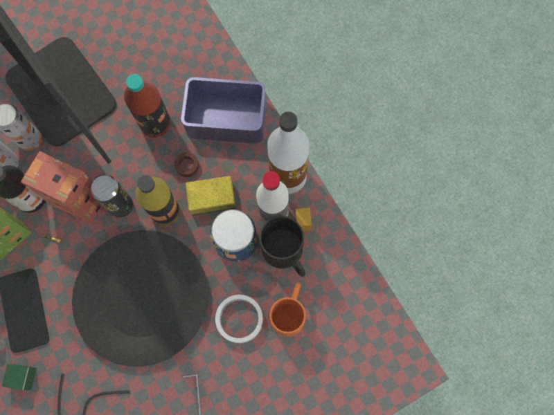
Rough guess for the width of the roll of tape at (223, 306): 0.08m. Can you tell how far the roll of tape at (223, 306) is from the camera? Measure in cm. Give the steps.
Physical span ≈ 9.1 cm
Edges: (215, 318), (262, 318)
Span in the image = 262 − 215 = 47 px
Focal length ≈ 650 px
Distance from the camera = focal length × physical span ÷ span in the image = 650 × 9.1 ÷ 47 = 125.9 cm
